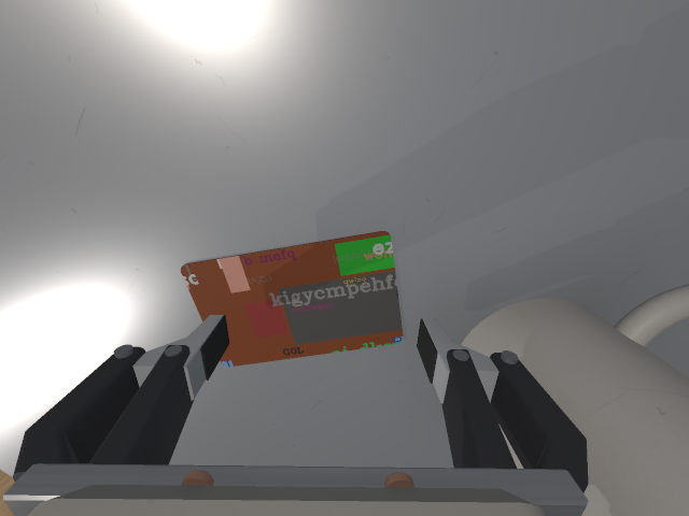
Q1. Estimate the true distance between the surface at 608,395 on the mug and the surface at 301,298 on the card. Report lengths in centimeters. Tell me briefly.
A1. Somewhere around 10.2 cm.

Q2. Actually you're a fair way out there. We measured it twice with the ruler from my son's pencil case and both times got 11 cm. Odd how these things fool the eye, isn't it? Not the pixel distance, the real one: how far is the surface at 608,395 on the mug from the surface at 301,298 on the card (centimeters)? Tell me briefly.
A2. It comes to 11 cm.

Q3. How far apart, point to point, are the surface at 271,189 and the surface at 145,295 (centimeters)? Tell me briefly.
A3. It comes to 7.9 cm.

